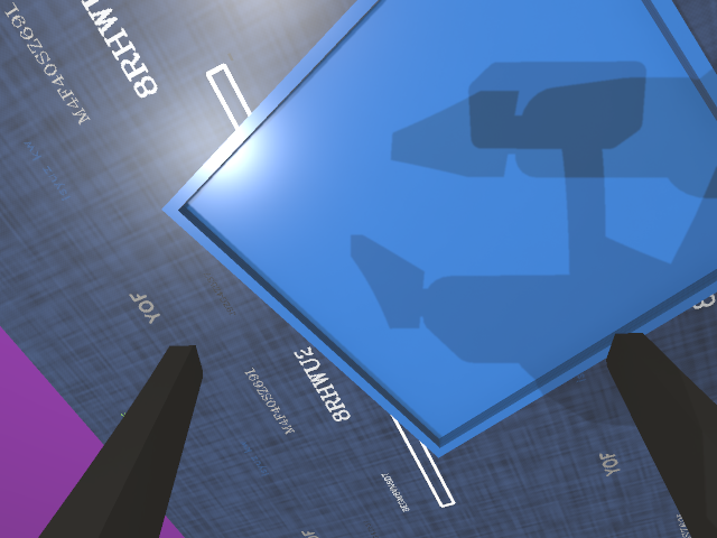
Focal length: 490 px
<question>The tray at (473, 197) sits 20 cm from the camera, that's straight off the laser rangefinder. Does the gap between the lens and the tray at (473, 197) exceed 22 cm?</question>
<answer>No</answer>
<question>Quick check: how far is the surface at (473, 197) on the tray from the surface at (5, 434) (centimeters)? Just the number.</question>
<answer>147</answer>
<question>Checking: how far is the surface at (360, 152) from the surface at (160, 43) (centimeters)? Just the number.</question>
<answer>9</answer>
